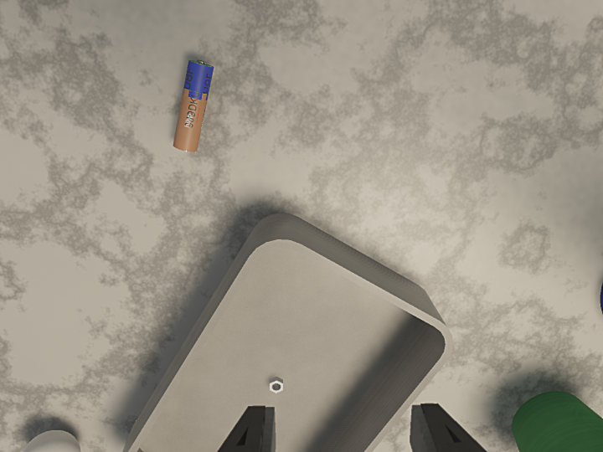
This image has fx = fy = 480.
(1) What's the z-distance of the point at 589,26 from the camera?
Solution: Its depth is about 279 millimeters.
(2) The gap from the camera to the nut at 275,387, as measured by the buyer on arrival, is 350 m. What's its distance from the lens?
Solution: About 350 millimeters, going by the photo. Is 350 m a typo?
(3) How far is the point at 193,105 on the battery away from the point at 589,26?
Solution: It comes to 233 millimeters.
